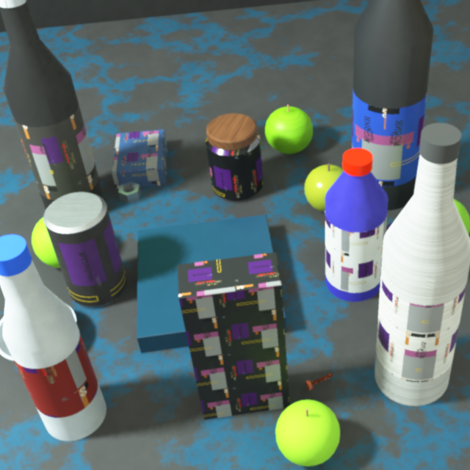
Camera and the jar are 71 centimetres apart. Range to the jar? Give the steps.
Distance: about 71.0 cm (from the question)
There's nothing to calculate: the depth is 71.0 cm.
